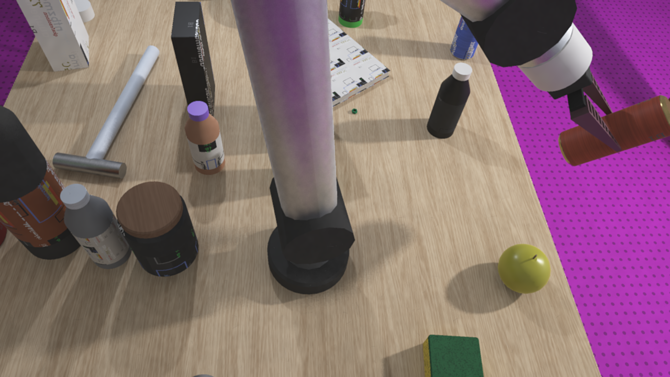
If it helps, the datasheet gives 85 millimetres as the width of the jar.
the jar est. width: 85 millimetres
